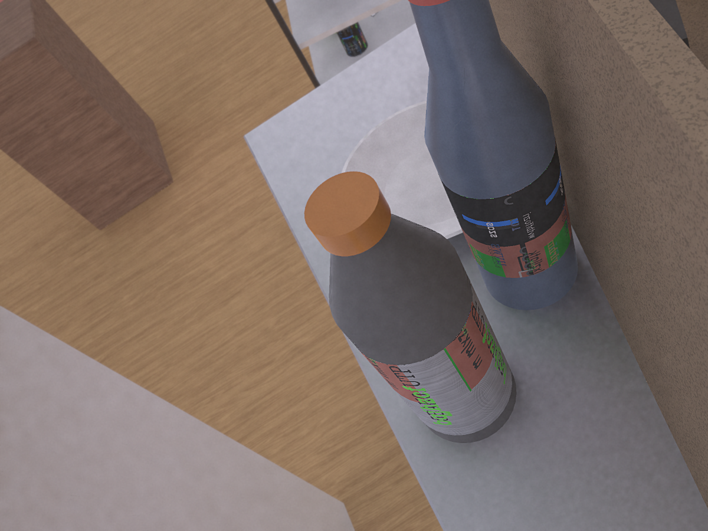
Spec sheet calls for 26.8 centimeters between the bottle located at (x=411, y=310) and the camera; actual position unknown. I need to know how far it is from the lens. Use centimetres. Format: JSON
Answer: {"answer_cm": 24}
